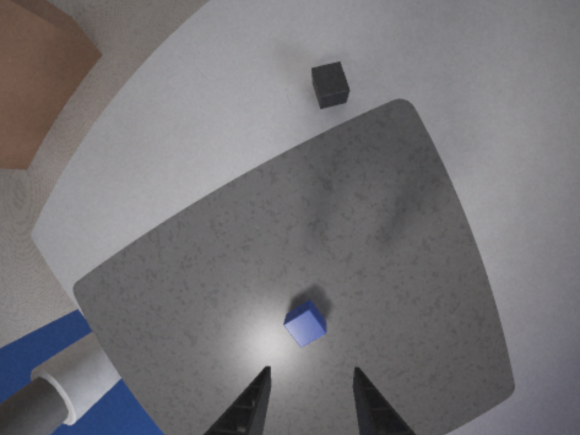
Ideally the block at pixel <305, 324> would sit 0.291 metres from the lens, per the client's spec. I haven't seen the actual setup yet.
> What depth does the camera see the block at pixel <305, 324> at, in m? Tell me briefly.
Close to 0.212 metres.
